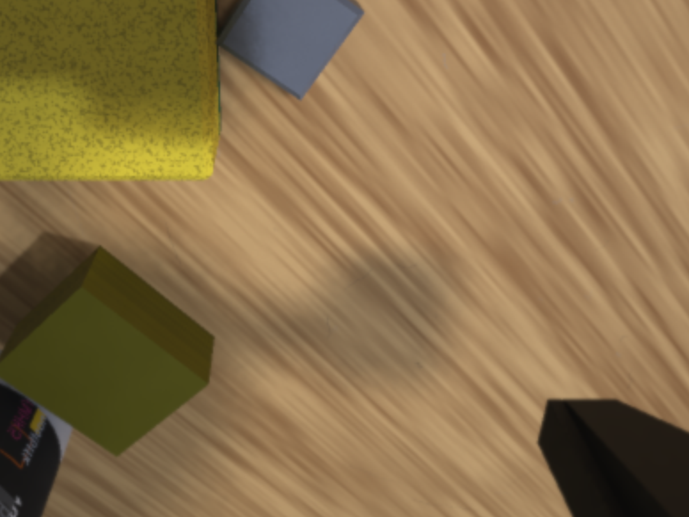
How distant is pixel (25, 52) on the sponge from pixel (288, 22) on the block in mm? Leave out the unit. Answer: 63
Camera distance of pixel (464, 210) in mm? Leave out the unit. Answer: 217
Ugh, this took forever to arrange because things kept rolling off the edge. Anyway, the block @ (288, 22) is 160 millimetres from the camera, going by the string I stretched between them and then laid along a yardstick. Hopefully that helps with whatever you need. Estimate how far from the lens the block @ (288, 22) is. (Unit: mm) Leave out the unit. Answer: 160
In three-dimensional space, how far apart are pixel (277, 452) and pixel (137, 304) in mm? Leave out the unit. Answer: 89
